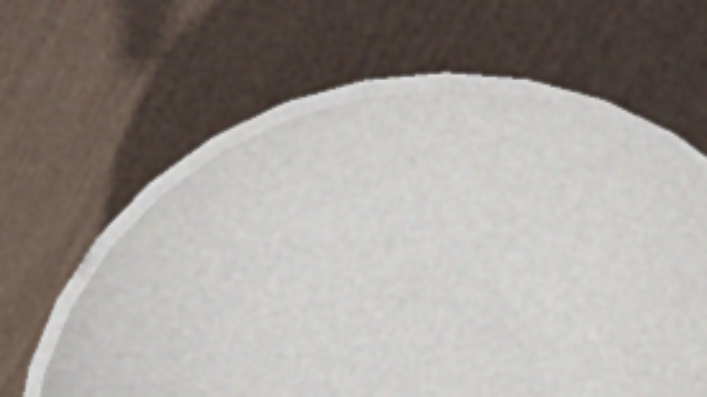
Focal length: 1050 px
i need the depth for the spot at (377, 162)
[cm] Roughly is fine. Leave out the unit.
24
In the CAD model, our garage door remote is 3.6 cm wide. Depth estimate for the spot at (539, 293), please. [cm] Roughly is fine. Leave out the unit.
27
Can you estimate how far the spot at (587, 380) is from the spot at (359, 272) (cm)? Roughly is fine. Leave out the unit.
7
